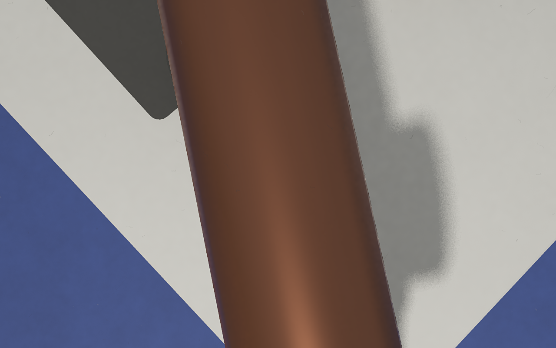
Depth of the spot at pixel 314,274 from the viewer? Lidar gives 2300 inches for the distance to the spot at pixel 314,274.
That 2300 inches doesn't fit this picture. I'd estimate 11.5 inches.

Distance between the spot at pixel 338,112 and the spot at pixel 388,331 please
That's roughly 3.8 inches.

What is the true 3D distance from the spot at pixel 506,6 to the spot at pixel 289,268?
Looks like 21.7 inches.

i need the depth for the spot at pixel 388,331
12.1 inches or so.

